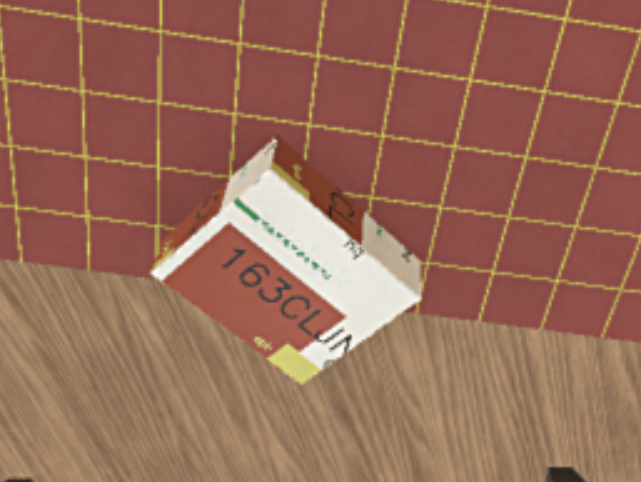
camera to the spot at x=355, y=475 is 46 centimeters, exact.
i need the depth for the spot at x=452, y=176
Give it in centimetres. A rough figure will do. 35
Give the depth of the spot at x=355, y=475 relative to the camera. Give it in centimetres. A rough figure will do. 46
